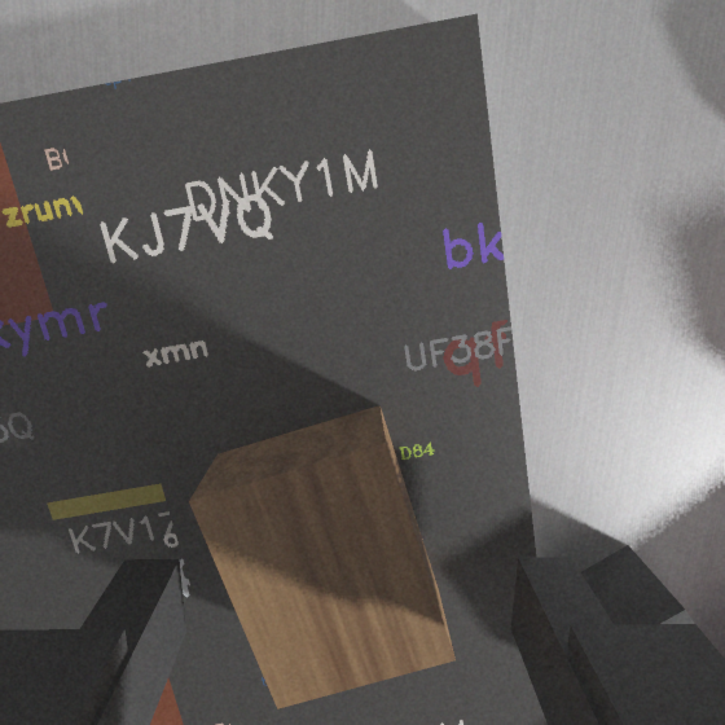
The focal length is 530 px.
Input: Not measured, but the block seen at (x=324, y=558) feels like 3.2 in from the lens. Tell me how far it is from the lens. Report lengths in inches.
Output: Approx. 4.1 in
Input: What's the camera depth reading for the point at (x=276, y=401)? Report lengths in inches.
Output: Approx. 4.8 in
